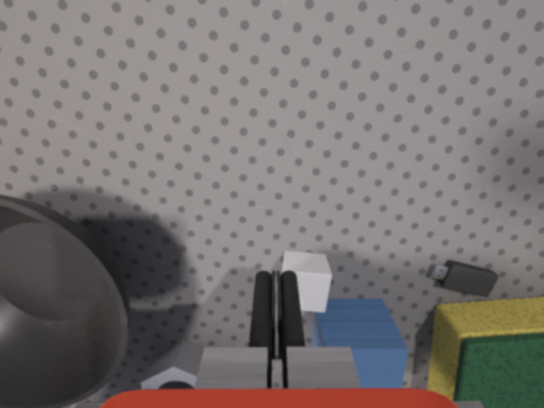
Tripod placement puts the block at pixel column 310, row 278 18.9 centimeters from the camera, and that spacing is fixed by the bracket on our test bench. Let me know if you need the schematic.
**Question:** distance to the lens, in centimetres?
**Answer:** 18.9

